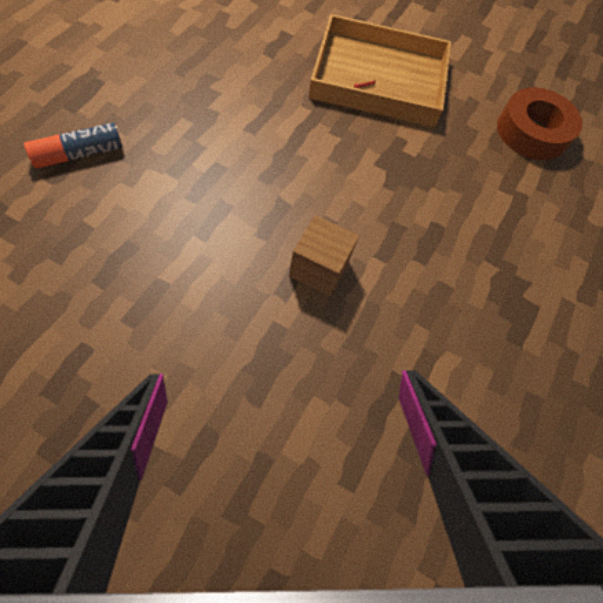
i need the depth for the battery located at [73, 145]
~33 centimeters

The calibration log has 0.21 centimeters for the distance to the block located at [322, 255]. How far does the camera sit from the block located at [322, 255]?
Roughly 29.2 centimeters. The 0.21 centimeters figure must have the wrong number or unit.

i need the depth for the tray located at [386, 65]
~42.3 centimeters

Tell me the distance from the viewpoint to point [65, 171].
~33.8 centimeters

